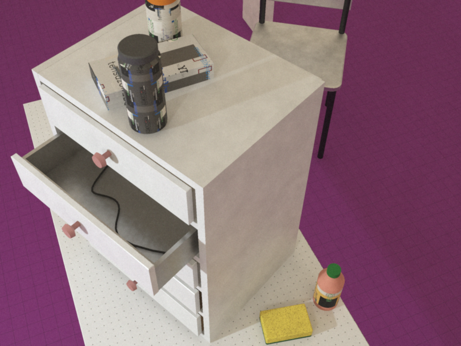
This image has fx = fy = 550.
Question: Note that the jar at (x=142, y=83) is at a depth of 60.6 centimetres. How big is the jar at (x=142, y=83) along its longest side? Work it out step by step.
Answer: Depth ≈ 60.6 cm (your figure)
Opposite edges: (135, 34), (151, 133)
Apparent span = √((151 − 135)² + (133 − 34)²) = 100 px
Real span = depth × apparent span ÷ focal length = 60.6 × 100 ÷ 550 = 11.0 cm
